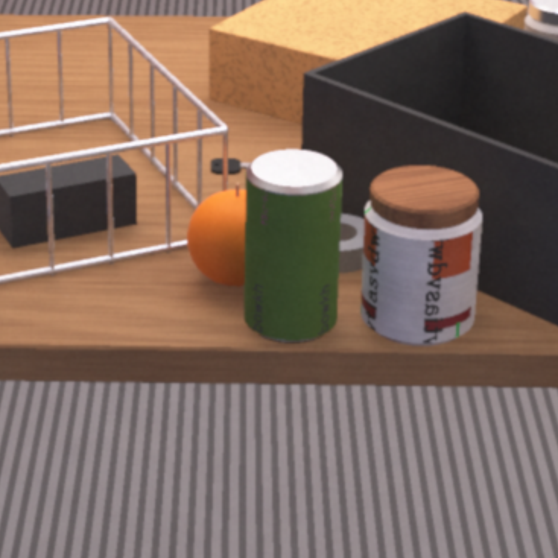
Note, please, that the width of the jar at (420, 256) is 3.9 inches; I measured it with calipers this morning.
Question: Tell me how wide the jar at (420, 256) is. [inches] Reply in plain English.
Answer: 3.9 inches

